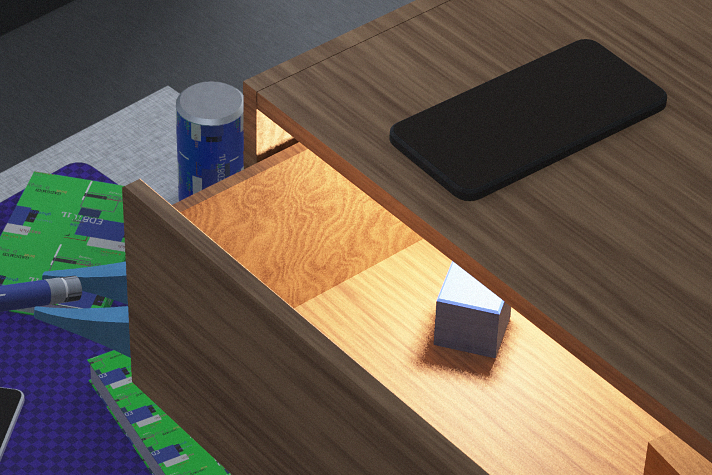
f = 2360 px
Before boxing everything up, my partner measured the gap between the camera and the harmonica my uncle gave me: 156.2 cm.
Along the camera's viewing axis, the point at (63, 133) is 338.4 cm out.
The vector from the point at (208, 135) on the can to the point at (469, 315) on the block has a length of 85.2 cm.
